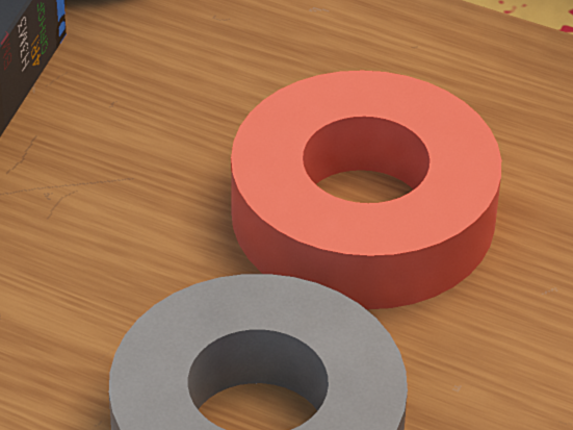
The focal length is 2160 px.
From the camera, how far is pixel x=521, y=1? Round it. 62 cm
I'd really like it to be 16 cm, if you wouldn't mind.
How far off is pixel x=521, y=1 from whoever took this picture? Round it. 62 cm
